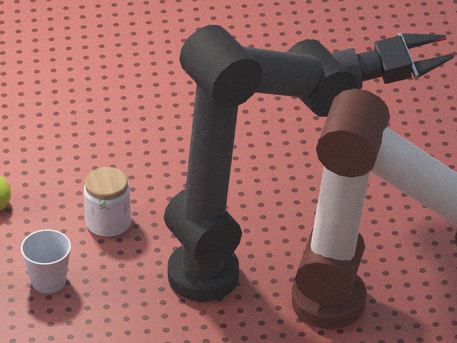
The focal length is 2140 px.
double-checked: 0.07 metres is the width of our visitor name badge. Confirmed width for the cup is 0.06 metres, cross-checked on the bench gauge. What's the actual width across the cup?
From what you told me, 0.06 metres.
